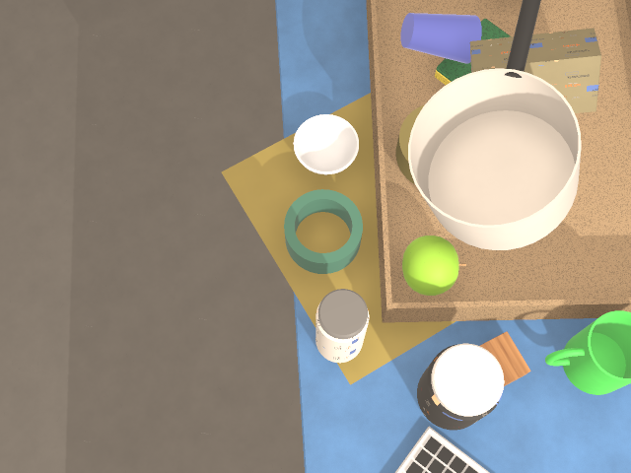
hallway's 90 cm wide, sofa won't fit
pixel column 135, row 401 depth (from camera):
170.3 cm
